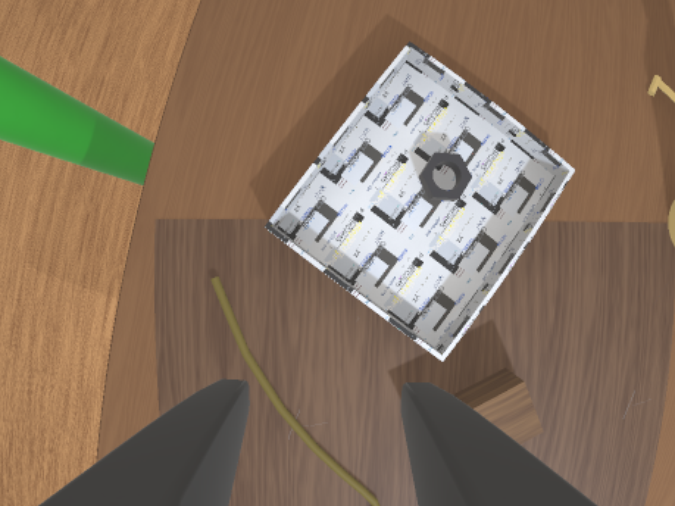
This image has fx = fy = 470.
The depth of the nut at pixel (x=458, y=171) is 32.9 cm.
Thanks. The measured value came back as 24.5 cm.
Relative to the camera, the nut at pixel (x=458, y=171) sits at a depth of 24.5 cm.
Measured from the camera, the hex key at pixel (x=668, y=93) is 24.9 cm away.
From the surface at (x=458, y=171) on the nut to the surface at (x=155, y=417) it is 22.5 cm.
